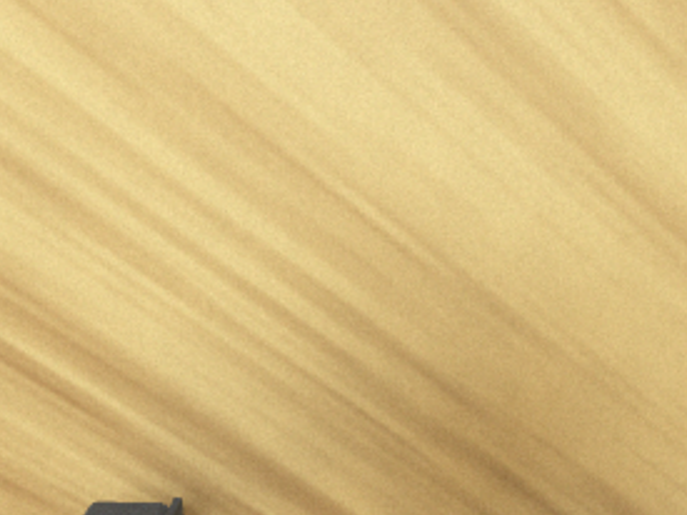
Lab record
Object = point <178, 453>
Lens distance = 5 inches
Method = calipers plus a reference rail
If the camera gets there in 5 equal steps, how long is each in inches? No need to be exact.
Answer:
1 inch
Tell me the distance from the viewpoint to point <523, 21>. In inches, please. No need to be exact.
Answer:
~4 inches
